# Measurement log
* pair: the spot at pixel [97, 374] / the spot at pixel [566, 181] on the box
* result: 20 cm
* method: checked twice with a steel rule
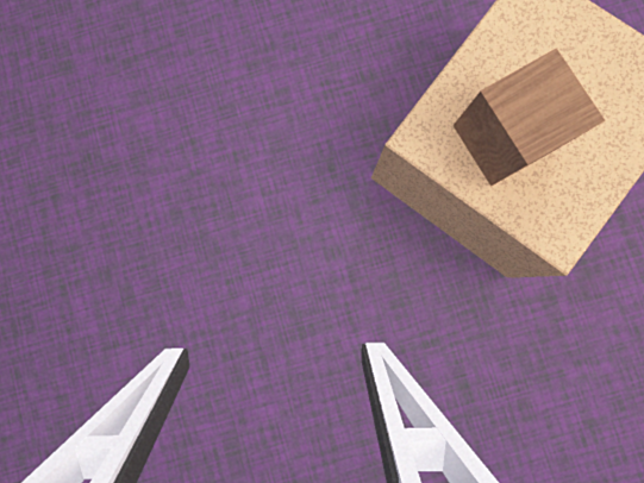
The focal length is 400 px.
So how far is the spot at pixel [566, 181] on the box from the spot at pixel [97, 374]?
20 cm.
